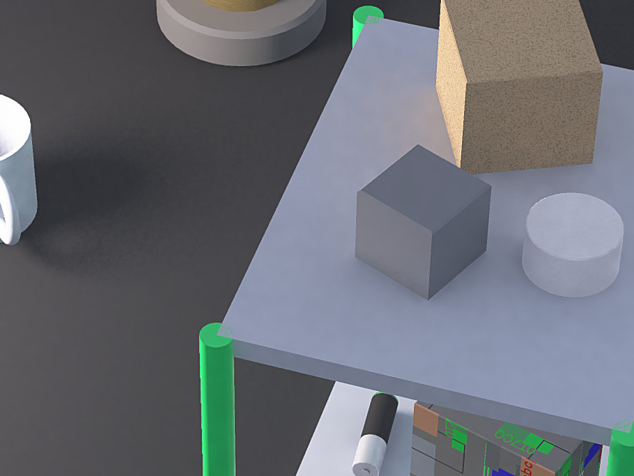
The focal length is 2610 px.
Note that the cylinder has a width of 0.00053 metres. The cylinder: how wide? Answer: Roughly 0.05 metres. The 0.00053 metres figure must have the wrong number or unit.
